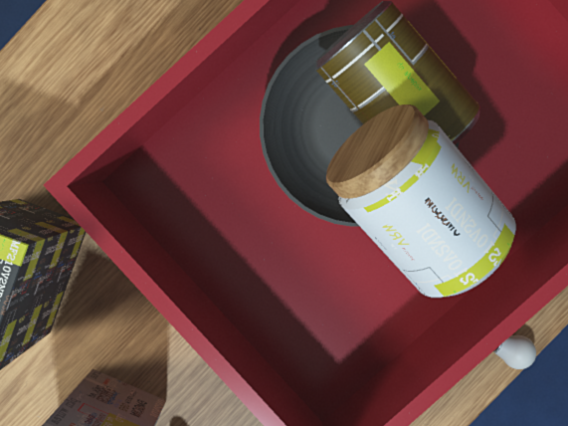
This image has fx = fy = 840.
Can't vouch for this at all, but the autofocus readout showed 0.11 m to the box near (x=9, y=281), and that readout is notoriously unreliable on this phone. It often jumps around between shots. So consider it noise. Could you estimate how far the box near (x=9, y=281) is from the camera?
0.542 m from the camera.
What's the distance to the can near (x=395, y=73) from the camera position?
Roughly 0.591 m from the viewpoint.
